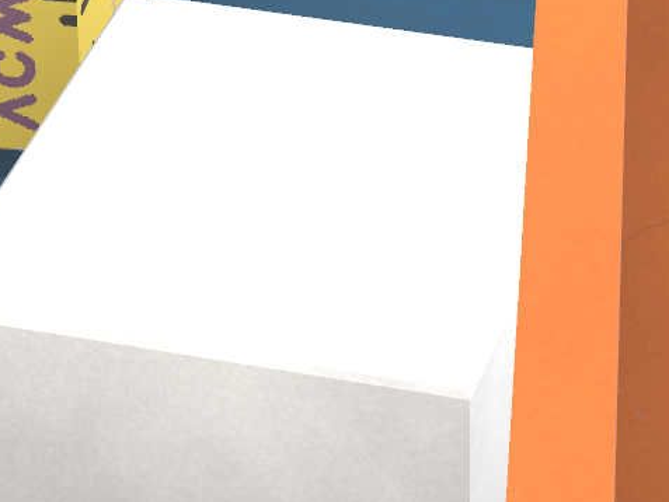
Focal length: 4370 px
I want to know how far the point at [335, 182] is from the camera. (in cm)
56 centimetres.
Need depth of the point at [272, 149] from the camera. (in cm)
56.7 centimetres.
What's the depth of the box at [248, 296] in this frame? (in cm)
53.9 centimetres.
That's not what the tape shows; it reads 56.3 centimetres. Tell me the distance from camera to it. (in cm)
56.3 centimetres.
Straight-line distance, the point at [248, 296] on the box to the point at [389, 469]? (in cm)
3 centimetres.
